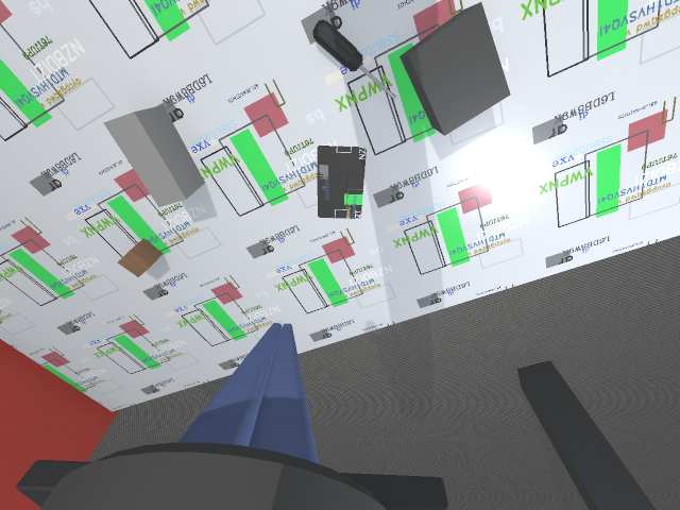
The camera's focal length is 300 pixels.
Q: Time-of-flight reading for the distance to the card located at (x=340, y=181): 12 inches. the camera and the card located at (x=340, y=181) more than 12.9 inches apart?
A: No
